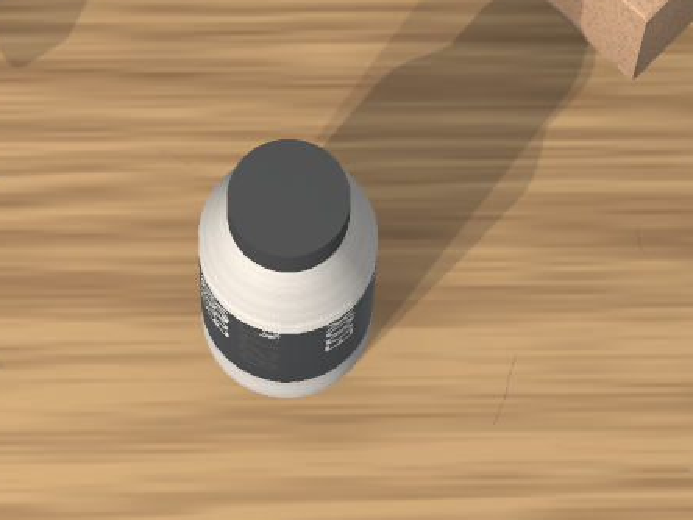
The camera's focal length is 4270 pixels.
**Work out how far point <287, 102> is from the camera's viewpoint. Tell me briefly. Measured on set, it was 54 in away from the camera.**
From what you told me, 54 in.

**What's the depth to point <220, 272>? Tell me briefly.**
49.6 in from the camera.

